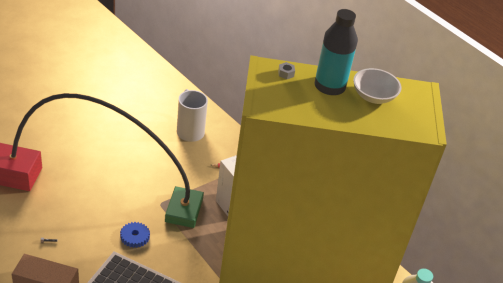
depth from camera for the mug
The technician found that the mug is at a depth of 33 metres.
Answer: Roughly 1.84 metres. The 33 metres figure must have the wrong number or unit.
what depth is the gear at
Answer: Approximately 1.65 metres
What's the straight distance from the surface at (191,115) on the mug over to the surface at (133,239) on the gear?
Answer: Approximately 0.34 metres
